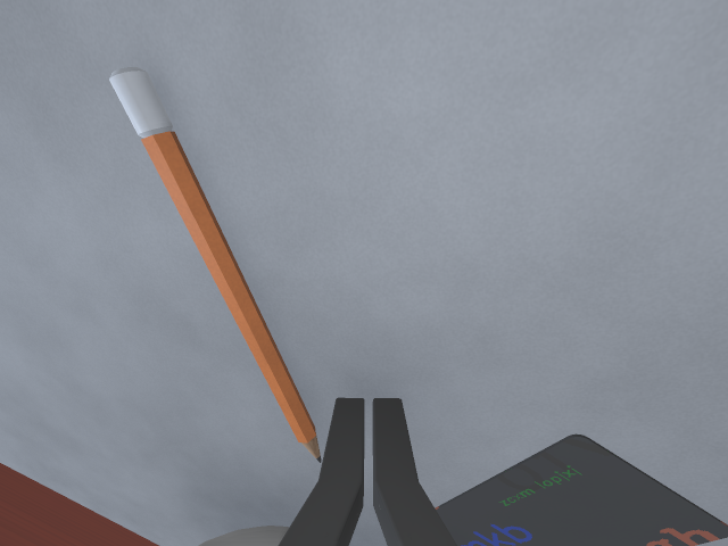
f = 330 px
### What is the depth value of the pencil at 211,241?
8.3 cm

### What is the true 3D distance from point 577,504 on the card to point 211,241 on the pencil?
13.3 cm

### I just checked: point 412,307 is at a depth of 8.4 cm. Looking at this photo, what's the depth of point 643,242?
6.3 cm

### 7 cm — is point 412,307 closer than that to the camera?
no

